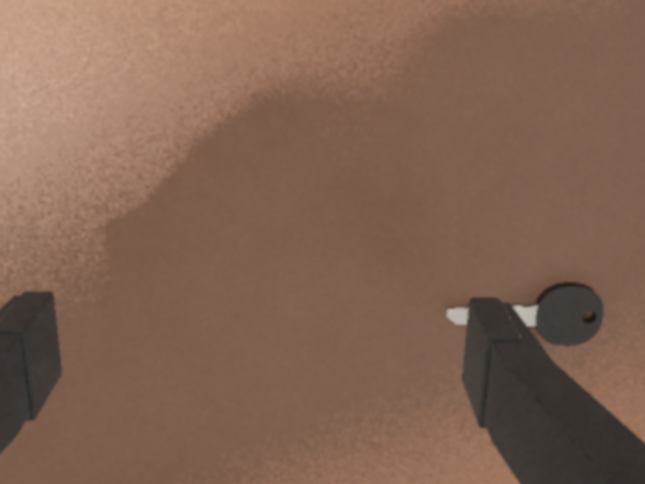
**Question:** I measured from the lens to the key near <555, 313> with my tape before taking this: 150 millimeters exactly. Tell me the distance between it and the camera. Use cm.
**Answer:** 15 cm.

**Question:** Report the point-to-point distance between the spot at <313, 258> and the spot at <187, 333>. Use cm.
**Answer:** 3.1 cm.

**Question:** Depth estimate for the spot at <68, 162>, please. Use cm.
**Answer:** 13.8 cm.

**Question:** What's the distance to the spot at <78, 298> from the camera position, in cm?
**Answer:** 14.9 cm.

